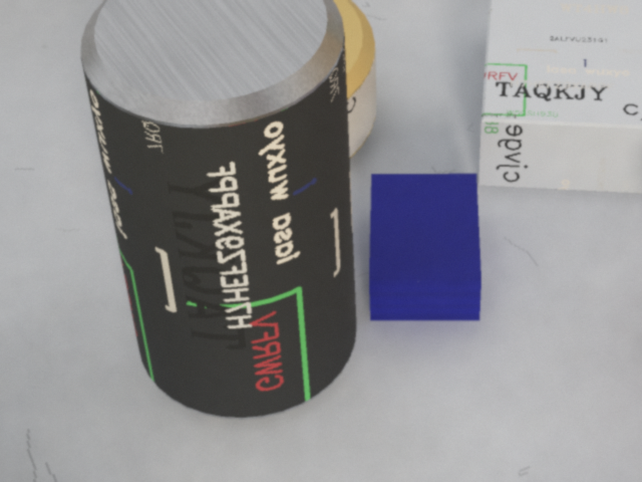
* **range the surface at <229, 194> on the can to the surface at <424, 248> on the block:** 4.1 inches
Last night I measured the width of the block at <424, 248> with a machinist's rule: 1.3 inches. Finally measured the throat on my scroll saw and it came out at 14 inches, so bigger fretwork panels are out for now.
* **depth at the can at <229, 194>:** 15 inches
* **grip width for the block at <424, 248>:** 1.3 inches
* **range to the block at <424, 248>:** 18.4 inches
